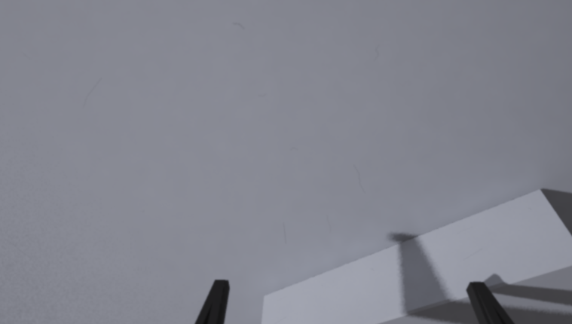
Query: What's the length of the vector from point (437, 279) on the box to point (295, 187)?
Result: 6 centimeters
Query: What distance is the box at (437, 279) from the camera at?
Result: 13.1 centimeters
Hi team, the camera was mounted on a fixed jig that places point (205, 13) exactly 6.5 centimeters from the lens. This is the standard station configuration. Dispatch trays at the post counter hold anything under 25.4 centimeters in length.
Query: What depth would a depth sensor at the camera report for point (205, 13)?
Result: 6.5 centimeters
